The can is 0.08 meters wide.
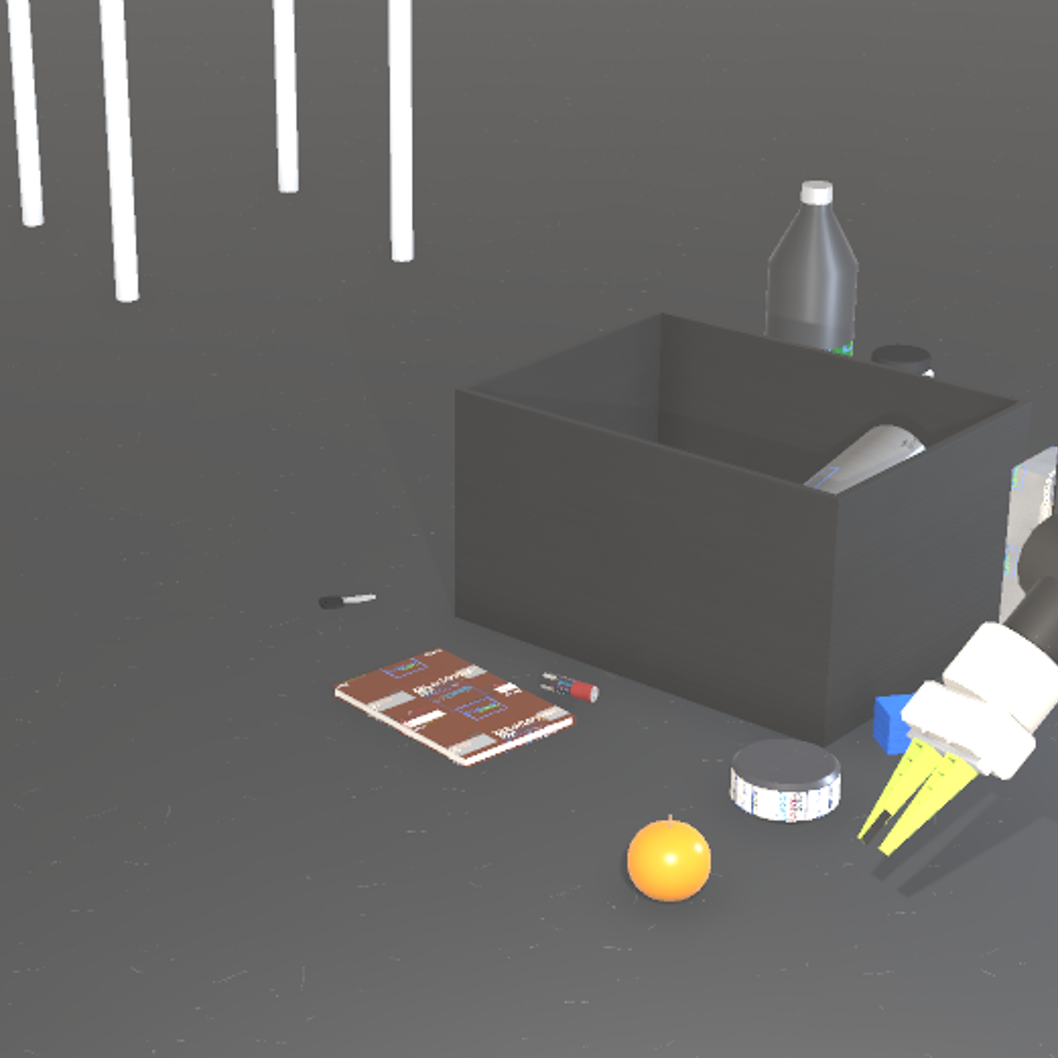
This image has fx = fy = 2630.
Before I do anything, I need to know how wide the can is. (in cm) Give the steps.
Physical size = 8.0 cm, as given
Answer: 8.0 cm
